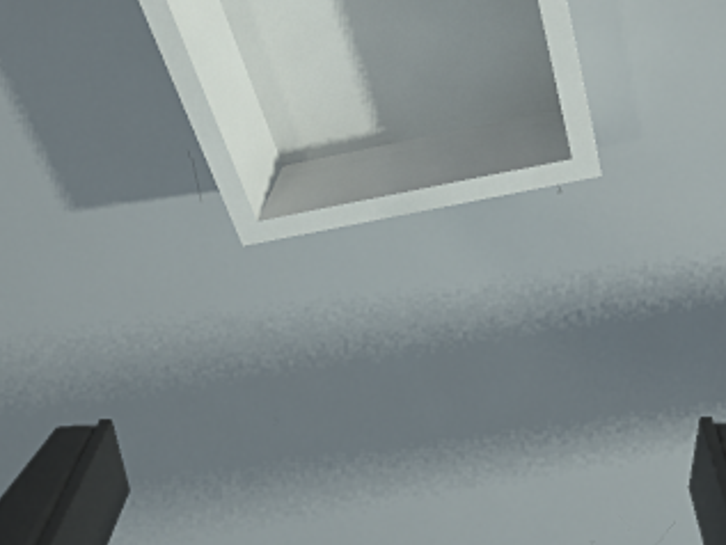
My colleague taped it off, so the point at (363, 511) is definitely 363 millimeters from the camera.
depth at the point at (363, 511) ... 363 millimeters
